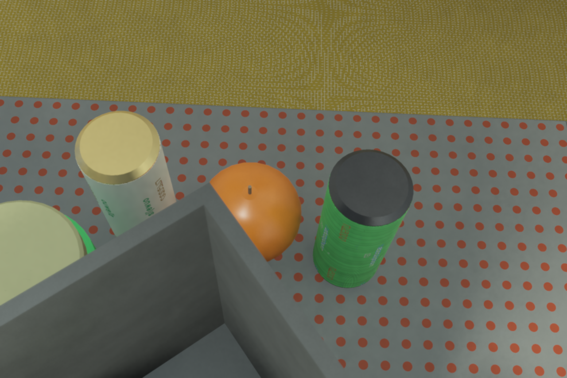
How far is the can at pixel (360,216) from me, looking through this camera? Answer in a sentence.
The can at pixel (360,216) has a depth from the camera of 0.393 meters.
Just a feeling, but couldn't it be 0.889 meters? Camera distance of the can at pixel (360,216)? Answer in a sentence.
The depth of the can at pixel (360,216) is 0.393 meters.
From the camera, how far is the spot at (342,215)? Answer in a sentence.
Relative to the camera, the spot at (342,215) sits at a depth of 0.399 meters.
